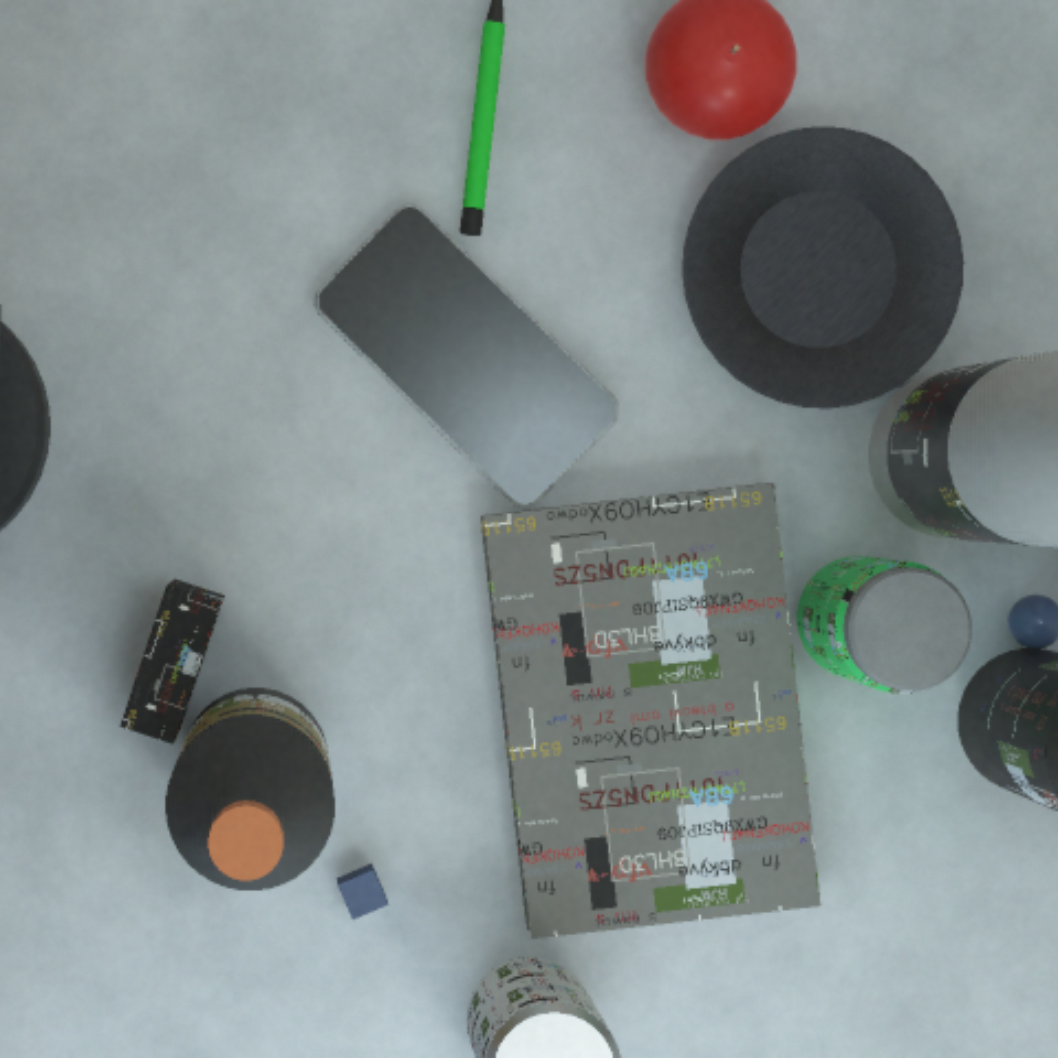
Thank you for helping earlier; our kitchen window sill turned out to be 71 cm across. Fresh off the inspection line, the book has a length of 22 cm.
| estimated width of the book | 15.1 cm. |
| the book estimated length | 22 cm. |
